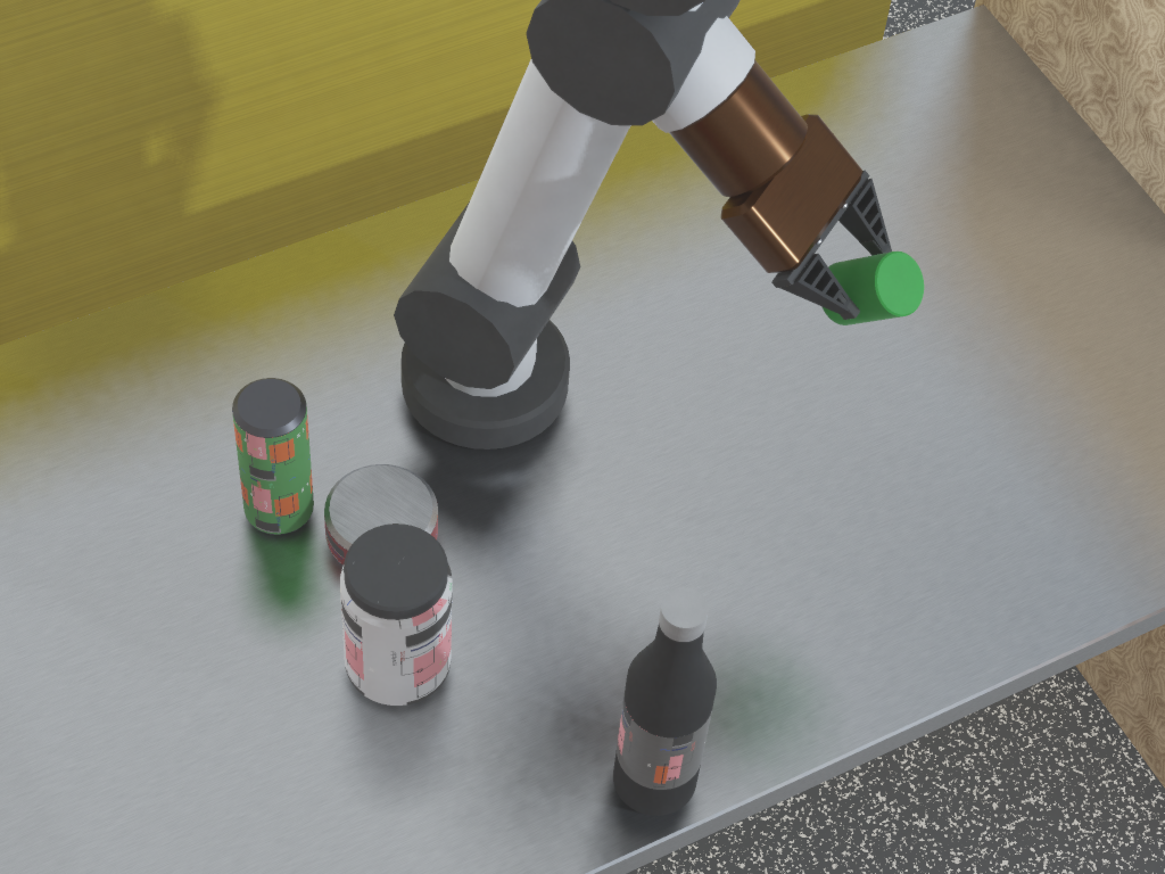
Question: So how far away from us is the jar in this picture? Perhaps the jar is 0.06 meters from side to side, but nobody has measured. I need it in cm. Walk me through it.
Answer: True size ≈ 7.5 cm
Opposite edges: (341, 614), (451, 614)
Apparent size = 451 − 341 = 110 px
Focal length ≈ 2260 px
Distance from the camera = focal length × true size ÷ apparent size = 2260 × 7.5 ÷ 110 = 154.1 cm
